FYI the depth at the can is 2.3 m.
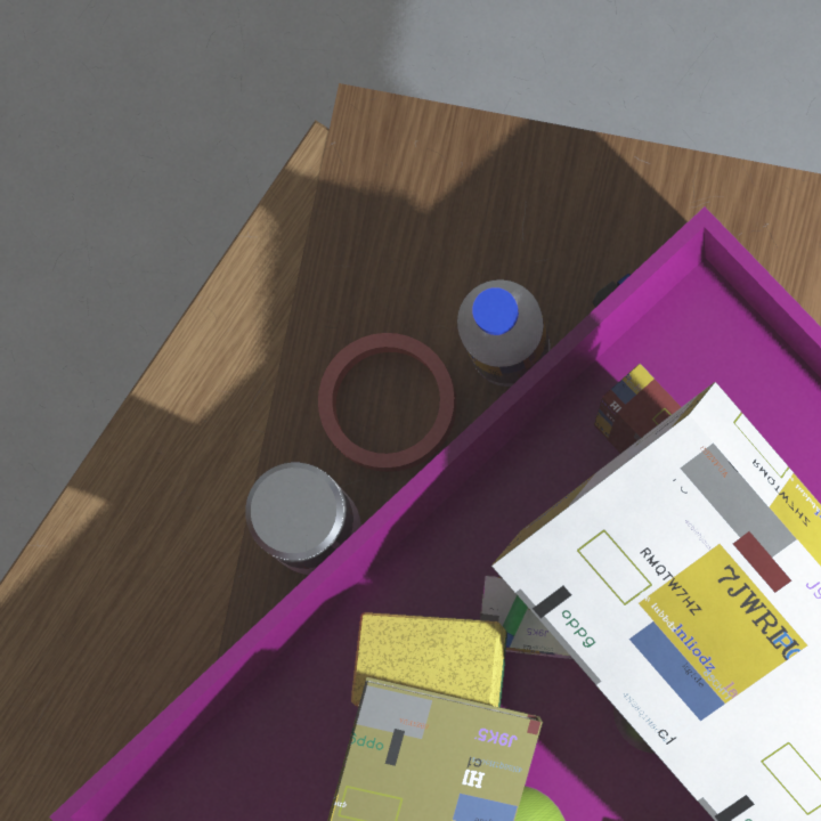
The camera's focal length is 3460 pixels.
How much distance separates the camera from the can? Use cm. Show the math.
Distance from the camera = 230.0 cm (from the question)
So the depth is 230.0 cm.
